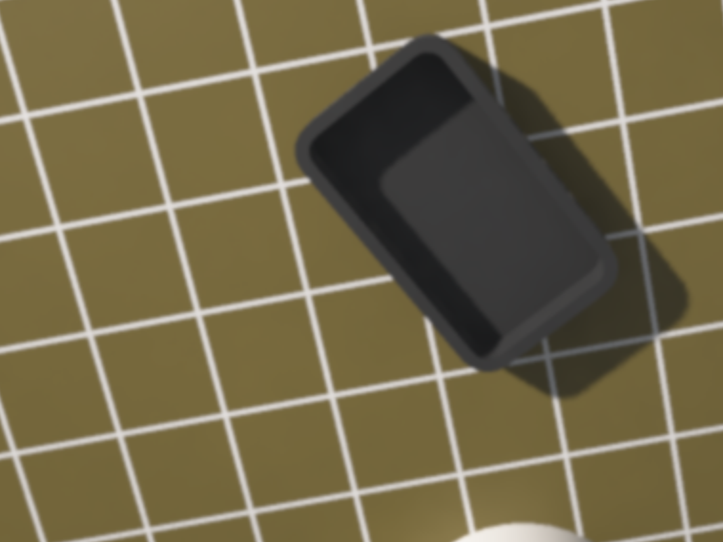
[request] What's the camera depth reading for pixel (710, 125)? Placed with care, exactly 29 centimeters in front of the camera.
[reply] 29 centimeters
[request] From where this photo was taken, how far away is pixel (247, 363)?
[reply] 32.5 centimeters
